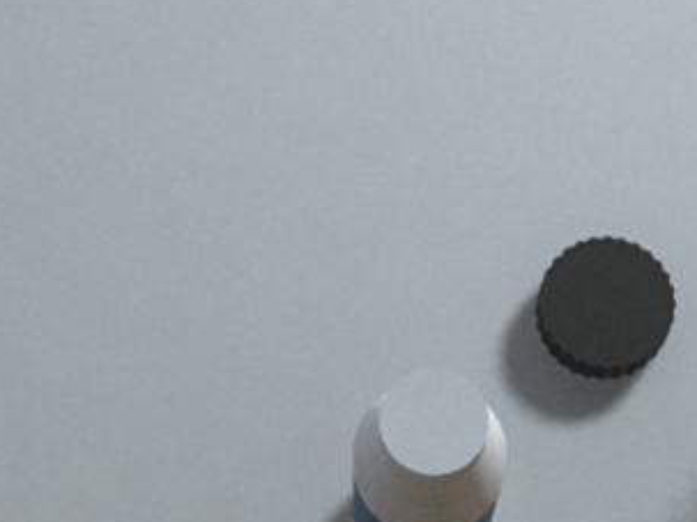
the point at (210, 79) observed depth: 0.824 m
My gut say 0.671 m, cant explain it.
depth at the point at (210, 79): 0.824 m
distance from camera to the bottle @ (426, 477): 0.651 m
